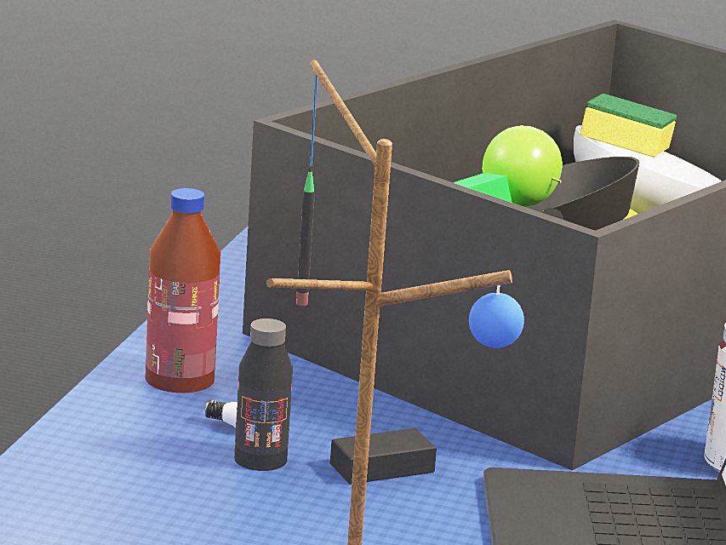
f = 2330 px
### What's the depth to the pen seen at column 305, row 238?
around 180 cm

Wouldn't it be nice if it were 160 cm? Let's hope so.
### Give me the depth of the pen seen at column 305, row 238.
around 180 cm

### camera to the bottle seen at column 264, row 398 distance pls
around 199 cm

